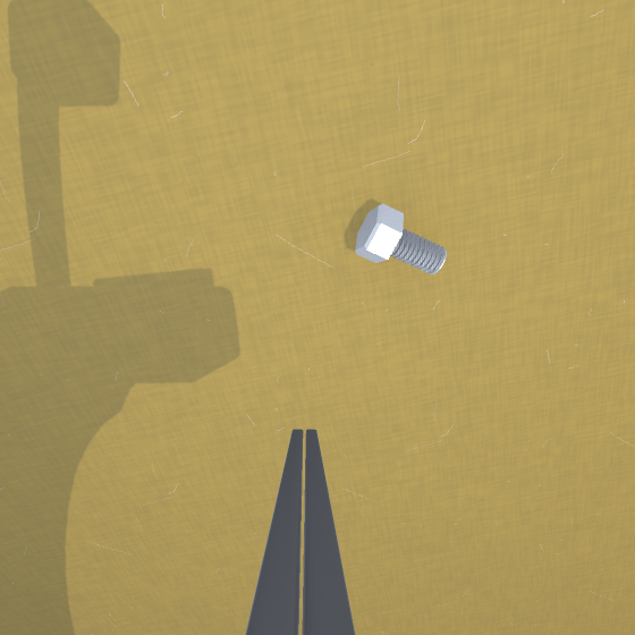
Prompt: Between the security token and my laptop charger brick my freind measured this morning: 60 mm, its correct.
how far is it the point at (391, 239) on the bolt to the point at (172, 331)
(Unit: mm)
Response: 135 mm

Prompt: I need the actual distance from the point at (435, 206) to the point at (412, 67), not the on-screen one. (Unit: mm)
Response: 67 mm

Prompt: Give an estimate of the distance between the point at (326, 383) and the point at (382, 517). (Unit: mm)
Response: 136 mm

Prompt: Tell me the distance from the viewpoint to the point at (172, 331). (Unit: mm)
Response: 261 mm

